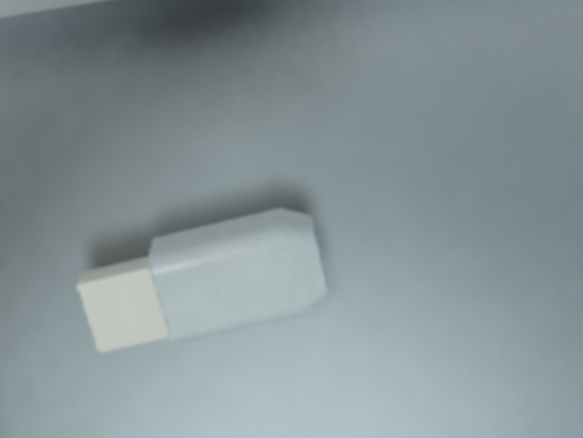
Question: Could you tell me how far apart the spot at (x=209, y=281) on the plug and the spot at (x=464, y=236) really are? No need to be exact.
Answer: From the spot at (x=209, y=281) on the plug to the spot at (x=464, y=236) it is 6 cm.

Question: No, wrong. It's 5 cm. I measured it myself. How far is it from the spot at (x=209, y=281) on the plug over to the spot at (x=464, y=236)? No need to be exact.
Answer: Straight-line distance, the spot at (x=209, y=281) on the plug to the spot at (x=464, y=236): 5 cm.

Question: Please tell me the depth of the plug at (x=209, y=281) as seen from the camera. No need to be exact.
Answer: The camera sees the plug at (x=209, y=281) at a depth of 21 cm.

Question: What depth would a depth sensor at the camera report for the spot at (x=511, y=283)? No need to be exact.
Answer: The z-distance from the camera to the spot at (x=511, y=283) is 23 cm.

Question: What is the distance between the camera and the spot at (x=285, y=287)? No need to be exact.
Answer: Measured from the camera, the spot at (x=285, y=287) is 21 cm away.

